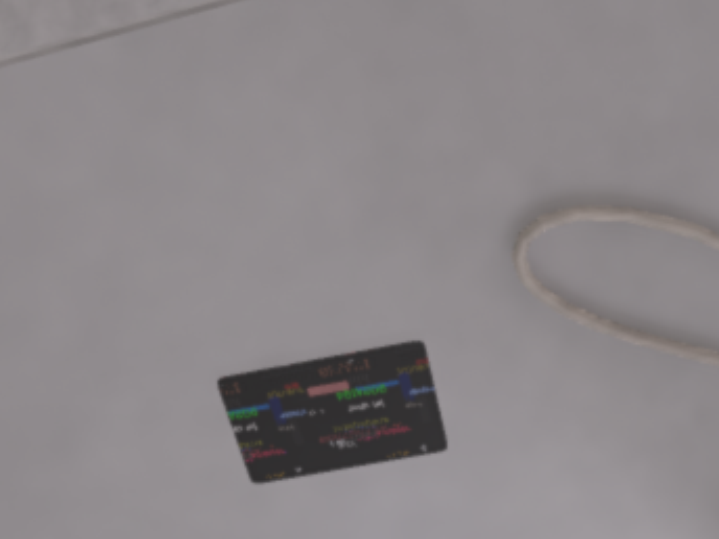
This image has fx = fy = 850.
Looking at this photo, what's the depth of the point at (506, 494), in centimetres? 36.6cm
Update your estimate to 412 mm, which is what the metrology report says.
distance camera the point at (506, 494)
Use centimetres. 41.2cm
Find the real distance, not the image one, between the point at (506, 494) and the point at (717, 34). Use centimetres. 22.8cm
